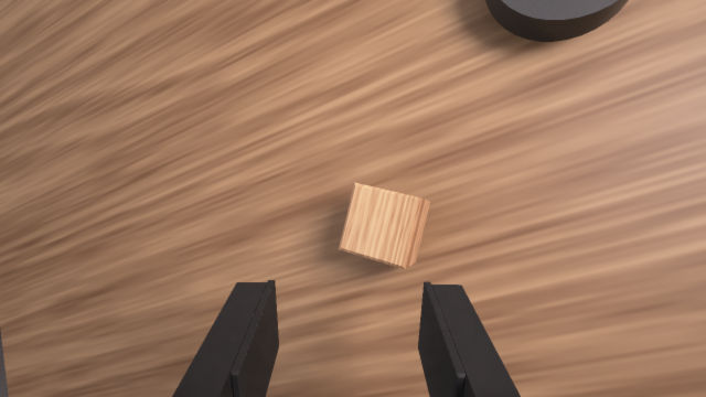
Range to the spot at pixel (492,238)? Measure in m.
0.17

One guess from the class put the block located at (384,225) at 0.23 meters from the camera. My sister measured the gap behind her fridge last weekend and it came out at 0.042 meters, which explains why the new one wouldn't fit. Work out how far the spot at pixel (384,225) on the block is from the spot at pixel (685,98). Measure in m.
0.14

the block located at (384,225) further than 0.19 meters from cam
No.

